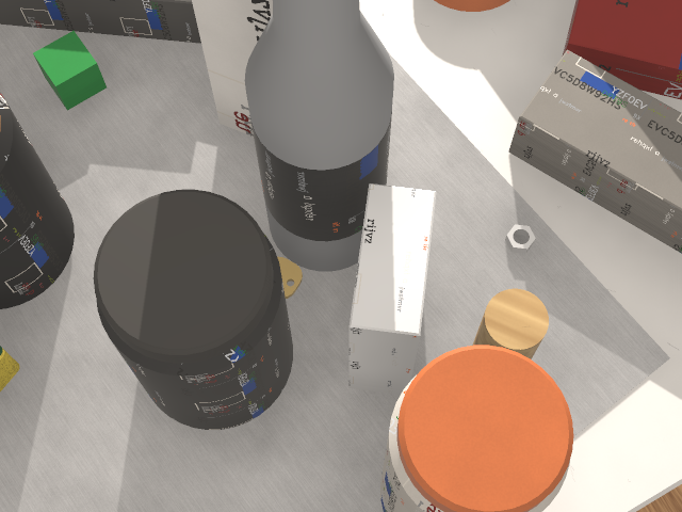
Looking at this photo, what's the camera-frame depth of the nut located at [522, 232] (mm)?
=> 542 mm
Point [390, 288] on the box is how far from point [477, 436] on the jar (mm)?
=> 85 mm
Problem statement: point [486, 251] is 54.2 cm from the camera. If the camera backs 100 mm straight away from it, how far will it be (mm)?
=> 642 mm
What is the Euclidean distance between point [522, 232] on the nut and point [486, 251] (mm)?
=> 21 mm
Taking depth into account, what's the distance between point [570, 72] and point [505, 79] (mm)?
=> 51 mm
